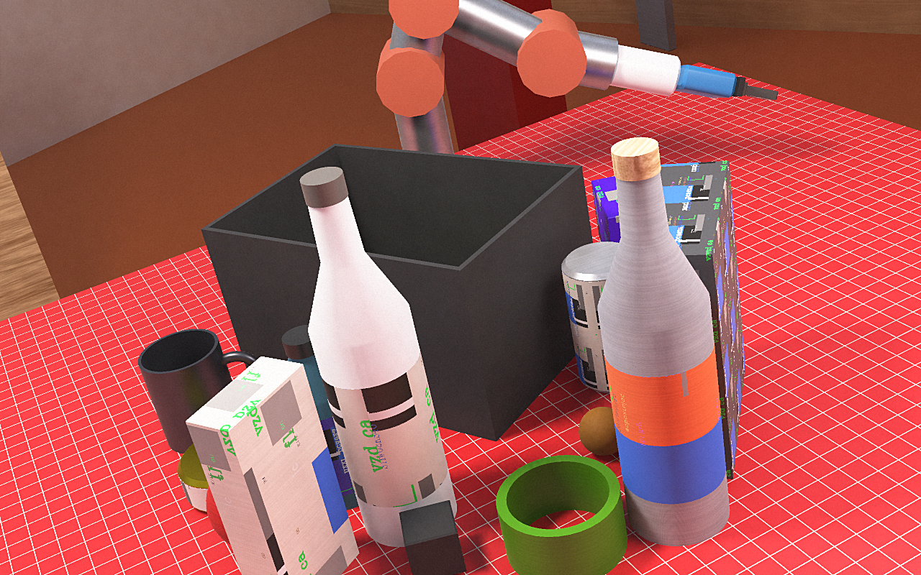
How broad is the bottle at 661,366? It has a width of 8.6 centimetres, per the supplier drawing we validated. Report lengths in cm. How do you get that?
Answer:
True span ≈ 8.6 cm (given)
There's nothing to calculate: the width is 8.6 cm.
